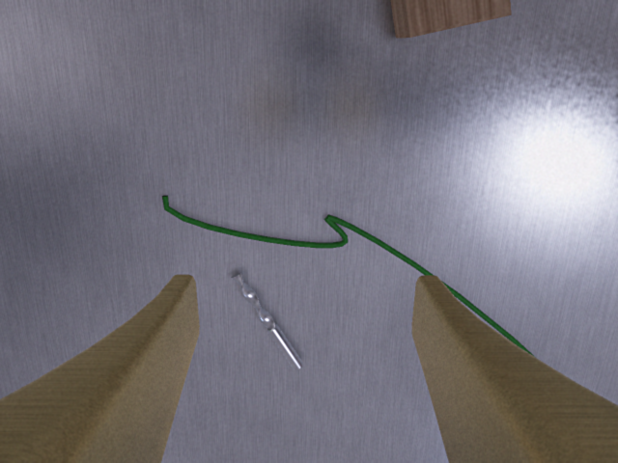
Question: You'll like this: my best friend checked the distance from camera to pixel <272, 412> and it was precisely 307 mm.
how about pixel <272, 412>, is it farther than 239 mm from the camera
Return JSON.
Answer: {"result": true}

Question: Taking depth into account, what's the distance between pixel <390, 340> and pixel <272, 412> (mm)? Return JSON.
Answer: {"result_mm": 86}

